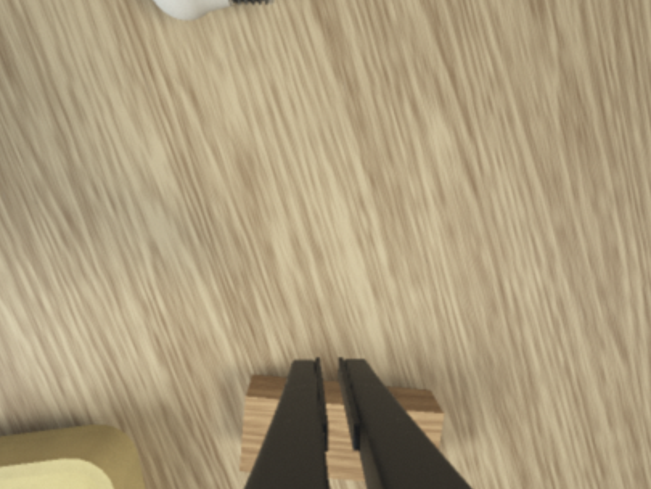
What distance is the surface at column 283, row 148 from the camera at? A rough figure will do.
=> approximately 0.17 m
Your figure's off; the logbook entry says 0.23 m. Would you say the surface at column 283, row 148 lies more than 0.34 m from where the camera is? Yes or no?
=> no
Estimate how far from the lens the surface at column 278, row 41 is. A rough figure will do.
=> approximately 0.22 m
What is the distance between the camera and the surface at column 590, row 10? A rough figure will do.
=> approximately 0.22 m
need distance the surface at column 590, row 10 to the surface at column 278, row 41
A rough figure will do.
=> approximately 0.18 m
